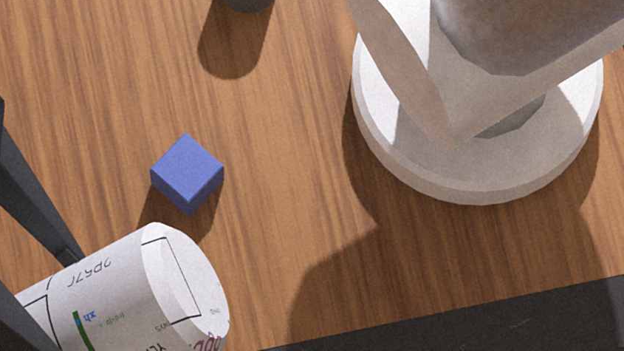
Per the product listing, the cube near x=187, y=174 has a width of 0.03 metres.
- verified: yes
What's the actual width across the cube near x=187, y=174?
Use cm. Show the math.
True size ≈ 3.0 cm, as given
So the width is 3.0 cm.
